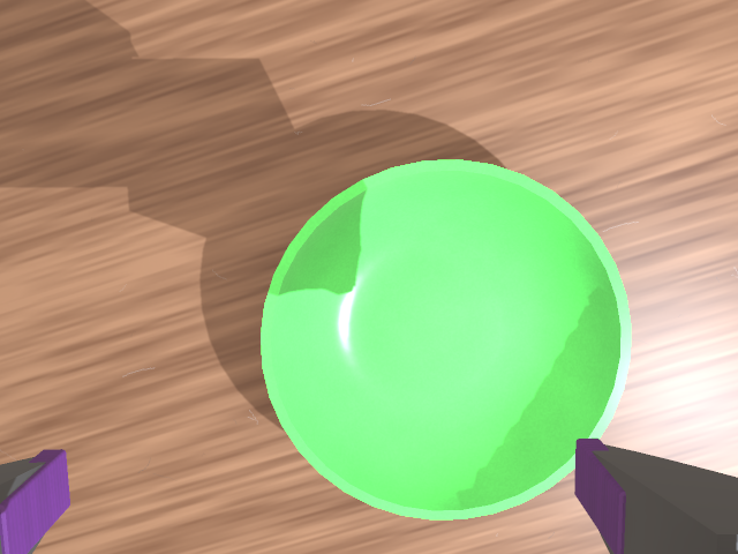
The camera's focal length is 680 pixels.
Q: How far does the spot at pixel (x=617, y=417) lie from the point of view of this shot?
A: 0.225 m
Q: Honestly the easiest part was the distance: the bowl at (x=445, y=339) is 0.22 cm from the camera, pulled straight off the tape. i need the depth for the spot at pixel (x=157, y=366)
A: 0.226 m
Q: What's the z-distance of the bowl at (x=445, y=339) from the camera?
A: Roughly 0.218 m. The 0.22 cm figure must have the wrong number or unit.
